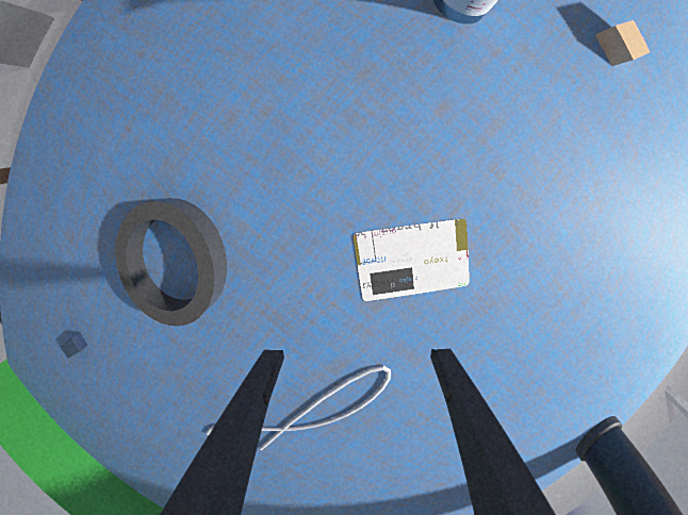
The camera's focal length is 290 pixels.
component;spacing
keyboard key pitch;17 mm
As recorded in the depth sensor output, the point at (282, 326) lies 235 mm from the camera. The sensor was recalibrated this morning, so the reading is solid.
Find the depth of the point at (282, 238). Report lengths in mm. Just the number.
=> 215
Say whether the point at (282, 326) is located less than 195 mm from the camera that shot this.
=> No.
